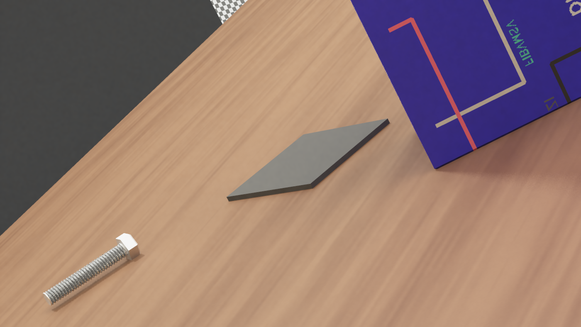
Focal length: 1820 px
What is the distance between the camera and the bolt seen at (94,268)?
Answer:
0.701 m.
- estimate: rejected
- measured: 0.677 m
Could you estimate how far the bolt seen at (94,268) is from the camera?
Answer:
0.677 m.
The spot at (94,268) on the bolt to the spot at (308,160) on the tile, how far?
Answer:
0.089 m.
